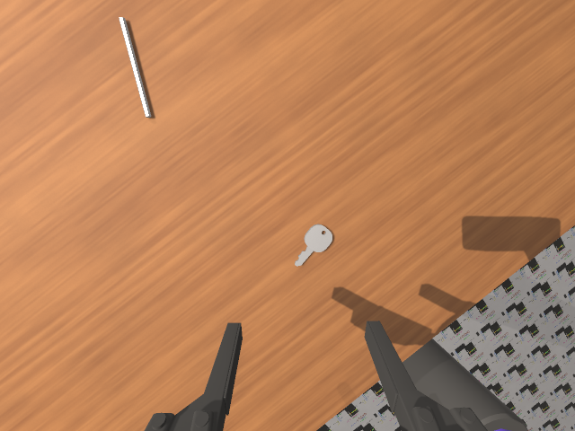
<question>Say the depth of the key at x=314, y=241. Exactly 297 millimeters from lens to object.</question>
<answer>297 millimeters</answer>
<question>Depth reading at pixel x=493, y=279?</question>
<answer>348 millimeters</answer>
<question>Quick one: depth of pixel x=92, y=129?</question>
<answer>248 millimeters</answer>
